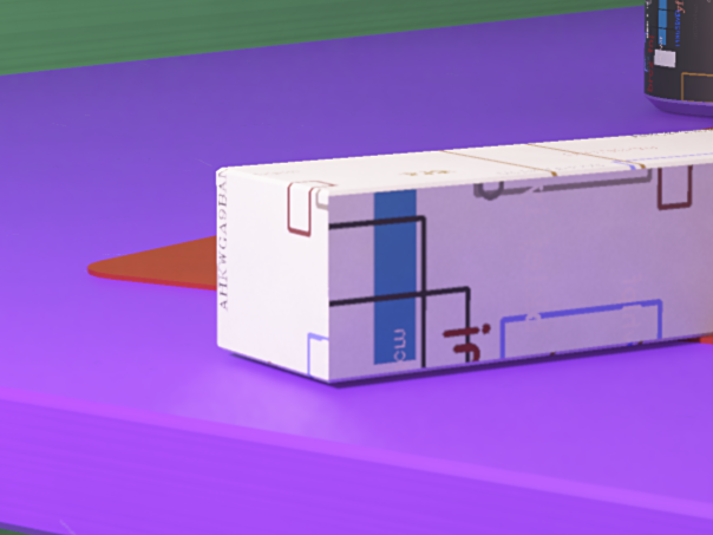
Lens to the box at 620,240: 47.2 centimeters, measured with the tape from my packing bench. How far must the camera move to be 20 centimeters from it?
That would be 27.2 centimeters.
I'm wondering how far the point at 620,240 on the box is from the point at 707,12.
It comes to 31.8 centimeters.
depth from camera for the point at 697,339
The depth is 48.4 centimeters.
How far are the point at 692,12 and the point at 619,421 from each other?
Straight line: 37 centimeters.
